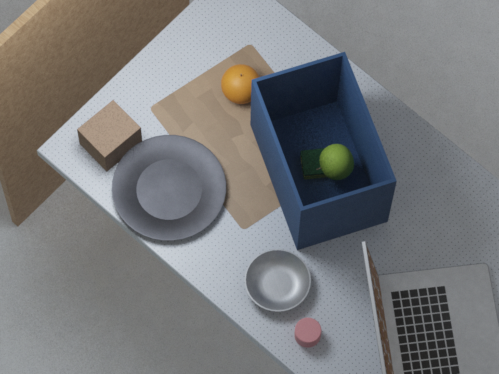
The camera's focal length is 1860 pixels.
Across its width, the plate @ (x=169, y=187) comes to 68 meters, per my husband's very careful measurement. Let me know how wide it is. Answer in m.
About 0.24 meters, going by the photo. Is 68 meters a typo?
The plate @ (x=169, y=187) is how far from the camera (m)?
It's roughly 3.88 meters from the lens.
